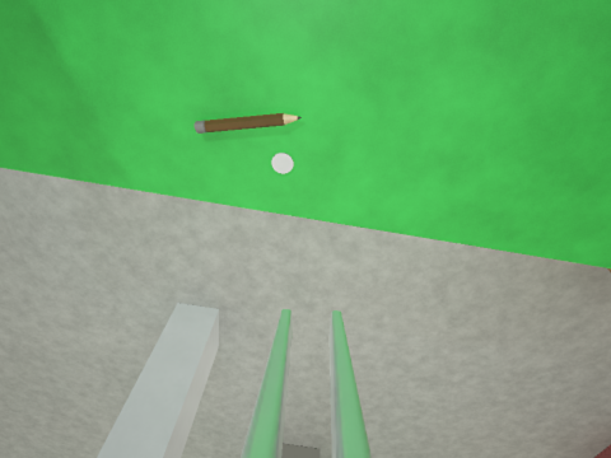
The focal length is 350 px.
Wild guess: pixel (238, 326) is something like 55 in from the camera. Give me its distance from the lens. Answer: Approx. 66.2 in.
